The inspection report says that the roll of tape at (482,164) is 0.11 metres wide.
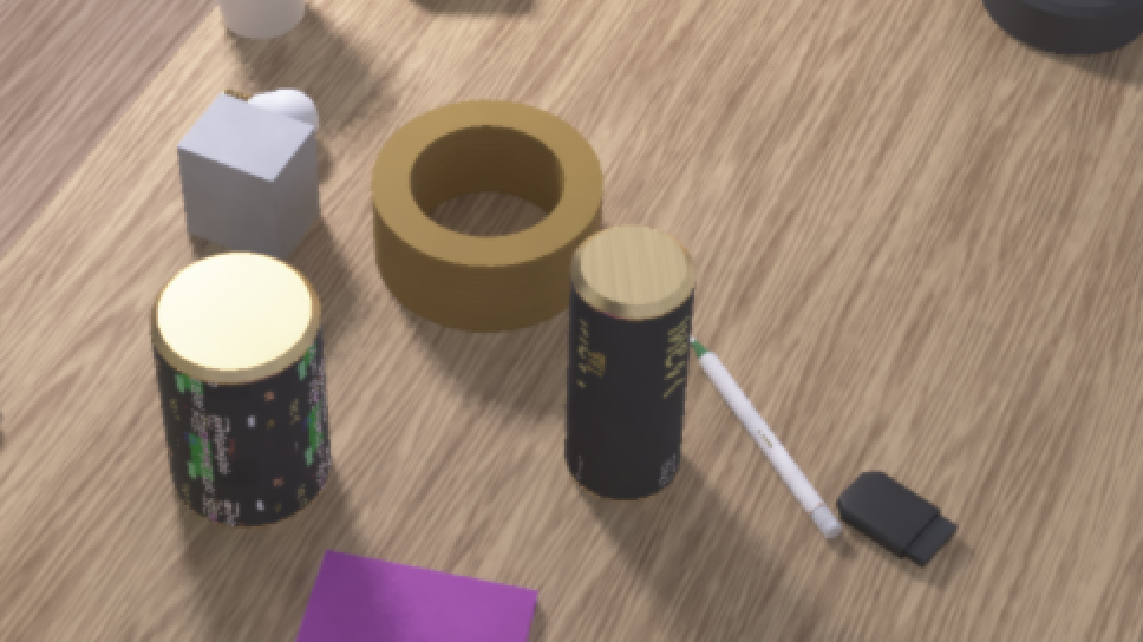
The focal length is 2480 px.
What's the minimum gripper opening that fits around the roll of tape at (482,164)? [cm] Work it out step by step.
True size = 11.0 cm (from the question)
No estimate is needed, so the answer is 11.0 cm.
